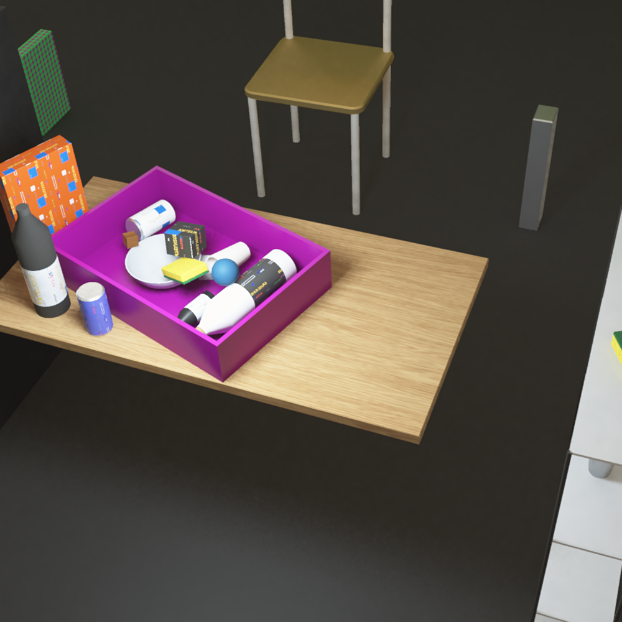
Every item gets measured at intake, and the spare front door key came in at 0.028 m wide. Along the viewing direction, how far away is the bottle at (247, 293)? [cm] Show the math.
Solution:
True size ≈ 7.7 cm
Edges: (234, 283), (255, 308)
Apparent size = √((255 - 234)² + (308 - 283)²) = 33 px
Focal length ≈ 980 px
Distance = focal length · true size / apparent size = 980 · 7.7 / 33 = 228.7 cm
